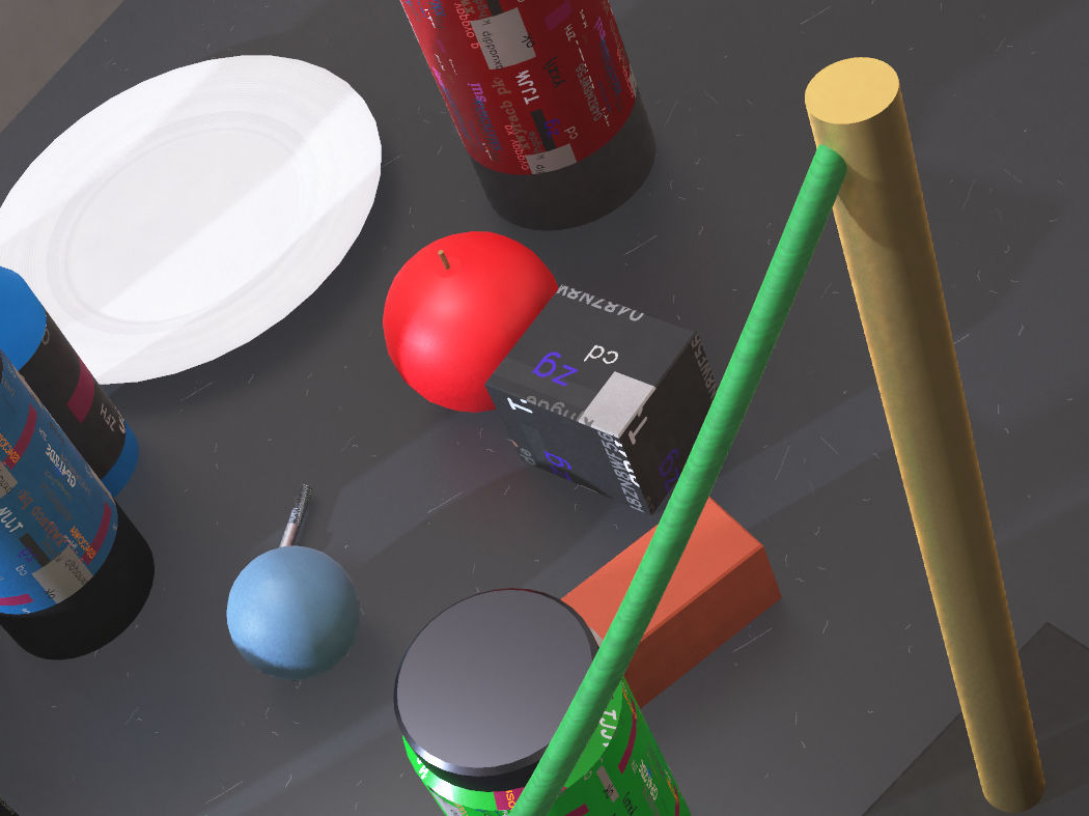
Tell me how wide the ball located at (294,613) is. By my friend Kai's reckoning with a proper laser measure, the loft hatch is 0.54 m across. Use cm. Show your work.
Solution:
Distance ≈ 84.7 cm
Edge pixels: (227, 612), (360, 612)
Span in the image = 360 - 227 = 133 px
Focal length ≈ 2030 px
Real span = distance · span in the image / focal length = 84.7 · 133 / 2030 = 5.5 cm
